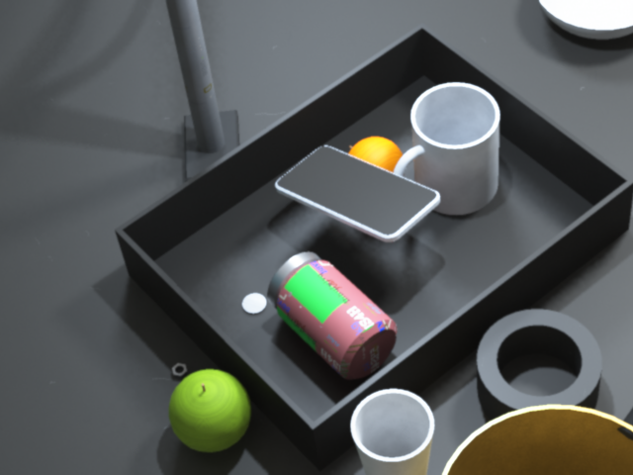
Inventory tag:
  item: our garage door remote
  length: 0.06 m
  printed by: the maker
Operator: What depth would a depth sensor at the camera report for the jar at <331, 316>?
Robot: about 1.36 m
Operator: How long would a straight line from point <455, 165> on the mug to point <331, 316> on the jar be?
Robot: about 0.2 m
